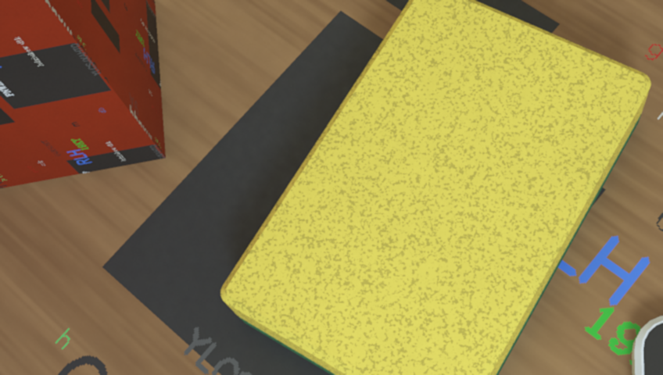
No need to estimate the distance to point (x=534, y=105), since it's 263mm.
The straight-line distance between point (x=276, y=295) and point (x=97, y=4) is 91mm.
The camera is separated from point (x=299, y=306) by 252mm.
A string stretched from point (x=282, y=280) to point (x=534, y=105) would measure 83mm.
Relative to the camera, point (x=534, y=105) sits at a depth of 263mm.
